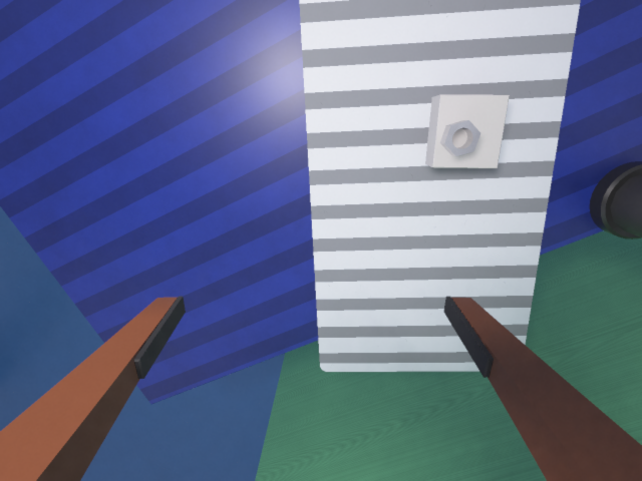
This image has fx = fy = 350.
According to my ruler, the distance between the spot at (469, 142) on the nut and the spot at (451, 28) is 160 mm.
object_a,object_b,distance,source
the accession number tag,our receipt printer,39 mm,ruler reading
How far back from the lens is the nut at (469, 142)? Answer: 455 mm
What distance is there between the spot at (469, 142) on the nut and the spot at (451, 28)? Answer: 160 mm
